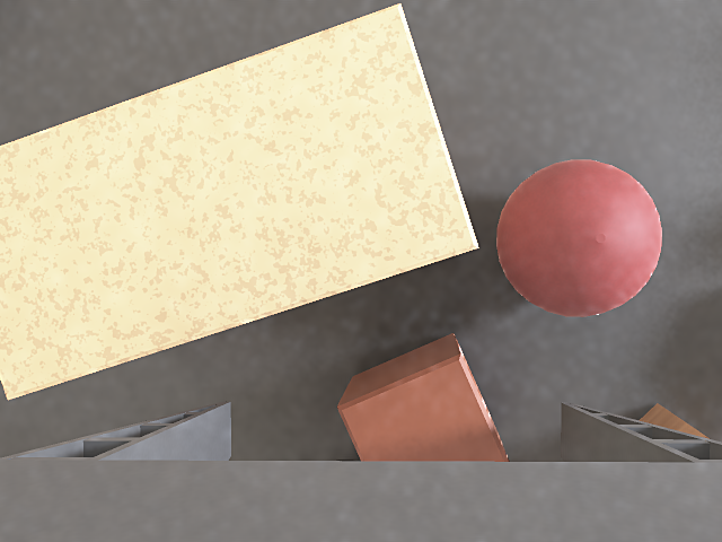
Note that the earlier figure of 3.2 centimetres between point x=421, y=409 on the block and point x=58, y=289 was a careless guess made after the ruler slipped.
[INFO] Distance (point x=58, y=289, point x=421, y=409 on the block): 8.1 centimetres
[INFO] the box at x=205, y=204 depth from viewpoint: 10.5 centimetres
